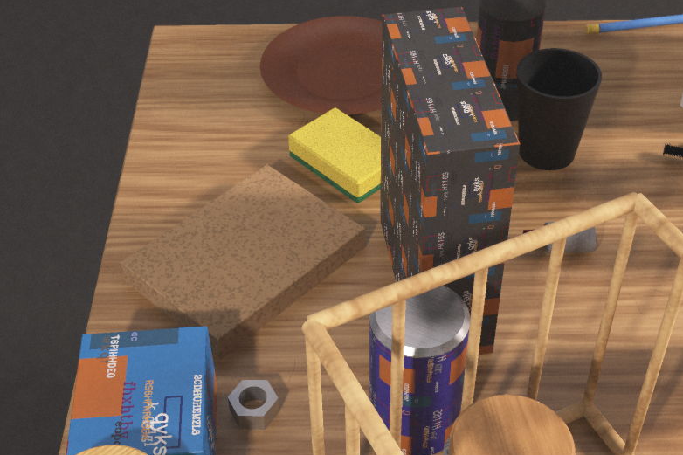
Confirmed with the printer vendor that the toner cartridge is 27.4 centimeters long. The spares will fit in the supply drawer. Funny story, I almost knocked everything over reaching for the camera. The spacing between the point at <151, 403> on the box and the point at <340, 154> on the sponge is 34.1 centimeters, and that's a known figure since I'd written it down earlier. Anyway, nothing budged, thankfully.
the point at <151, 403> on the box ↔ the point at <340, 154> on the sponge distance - 34.1 centimeters
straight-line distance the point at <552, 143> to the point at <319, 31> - 31.5 centimeters
